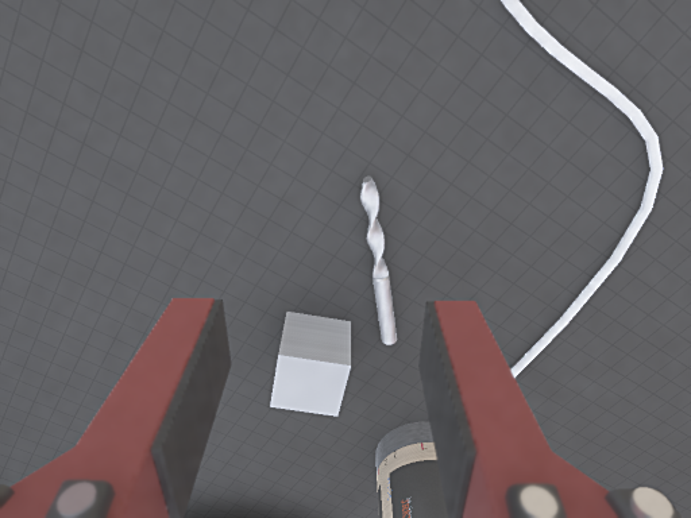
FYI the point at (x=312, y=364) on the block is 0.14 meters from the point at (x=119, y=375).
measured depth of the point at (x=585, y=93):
0.21 meters.
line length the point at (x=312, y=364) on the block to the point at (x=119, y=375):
0.14 meters.
